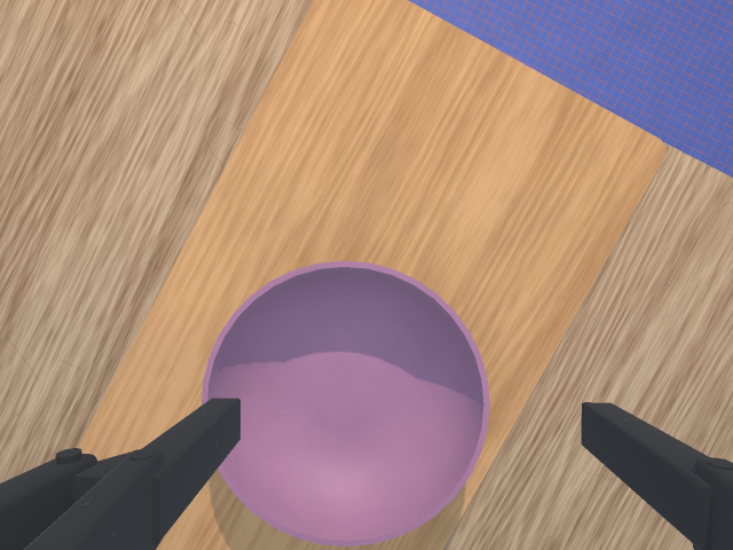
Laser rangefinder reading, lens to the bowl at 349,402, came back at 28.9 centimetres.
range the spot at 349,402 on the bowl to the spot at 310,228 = 11.2 centimetres
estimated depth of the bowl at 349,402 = 28.9 centimetres
